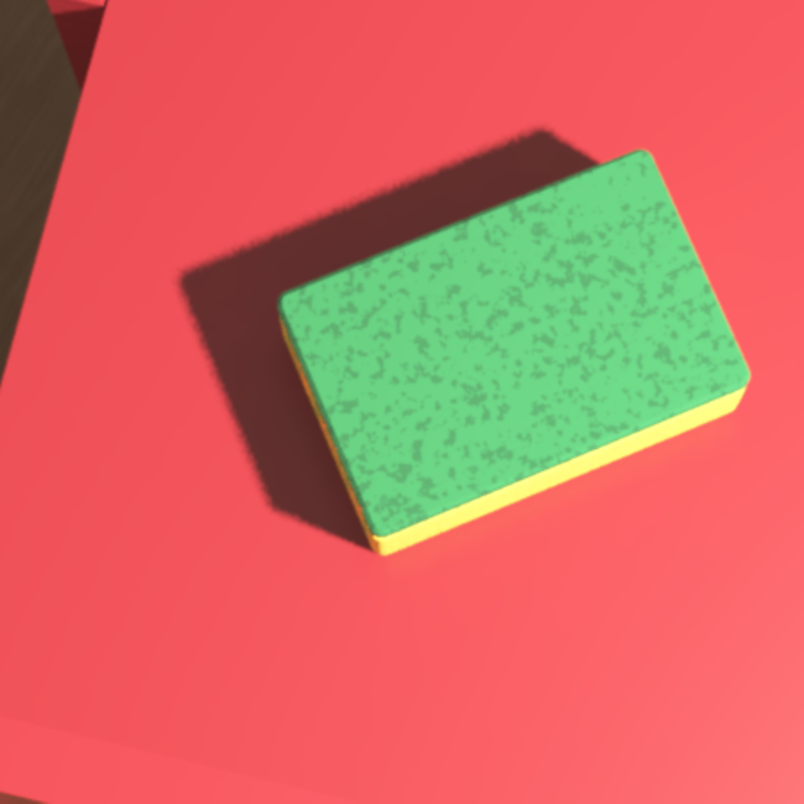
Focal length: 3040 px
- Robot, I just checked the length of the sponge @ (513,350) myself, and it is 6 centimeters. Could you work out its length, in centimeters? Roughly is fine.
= 6
